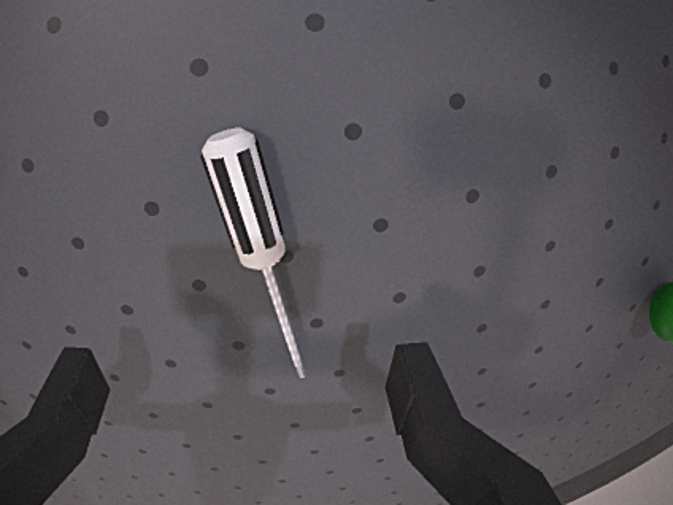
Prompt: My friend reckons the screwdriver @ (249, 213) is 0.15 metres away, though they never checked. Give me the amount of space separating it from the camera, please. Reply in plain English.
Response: The screwdriver @ (249, 213) sits about 0.13 metres away.

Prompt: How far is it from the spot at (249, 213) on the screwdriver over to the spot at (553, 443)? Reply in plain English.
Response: Estimated: 0.38 metres.

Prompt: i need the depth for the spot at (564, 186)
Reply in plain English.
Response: It's roughly 0.16 metres from the lens.

